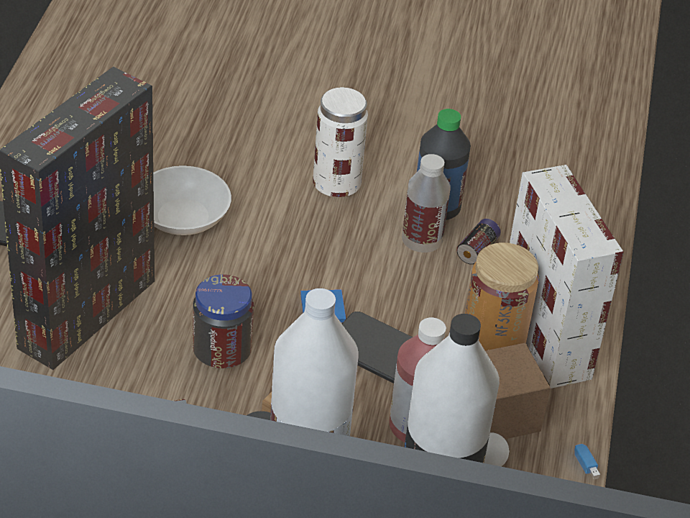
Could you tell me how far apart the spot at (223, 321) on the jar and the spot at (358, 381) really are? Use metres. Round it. 0.2 m
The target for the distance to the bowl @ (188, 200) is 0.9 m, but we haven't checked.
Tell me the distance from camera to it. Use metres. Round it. 2.3 m
